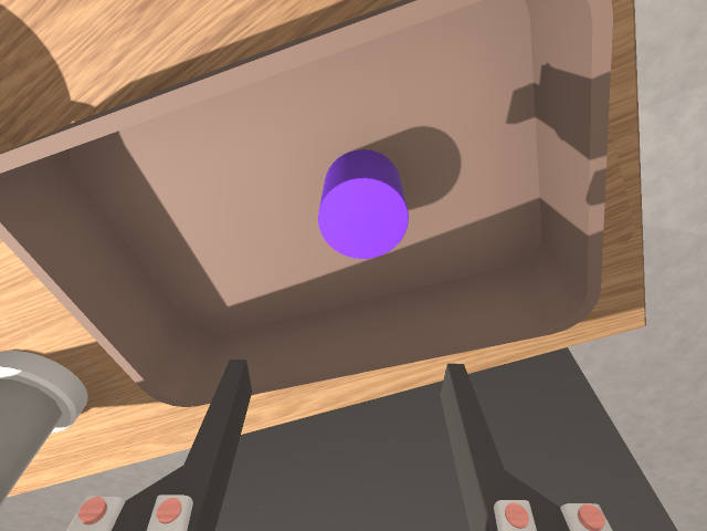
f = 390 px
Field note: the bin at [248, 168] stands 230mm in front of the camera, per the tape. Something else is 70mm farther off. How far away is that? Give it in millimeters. 300mm
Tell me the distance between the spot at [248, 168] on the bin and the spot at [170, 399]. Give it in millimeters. 157mm
